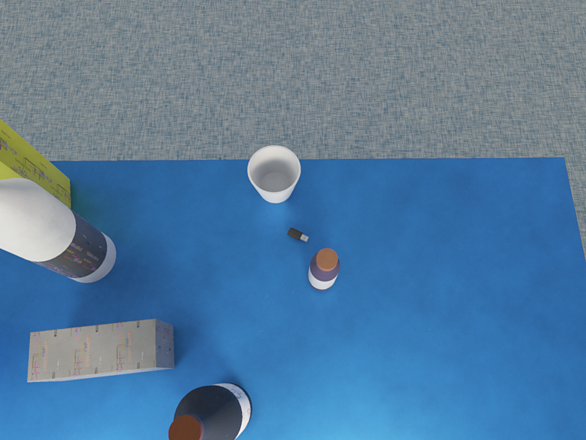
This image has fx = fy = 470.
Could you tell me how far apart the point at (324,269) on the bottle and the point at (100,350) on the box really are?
~12.8 in

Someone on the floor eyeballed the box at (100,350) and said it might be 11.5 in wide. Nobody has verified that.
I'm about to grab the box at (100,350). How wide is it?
~2.7 in

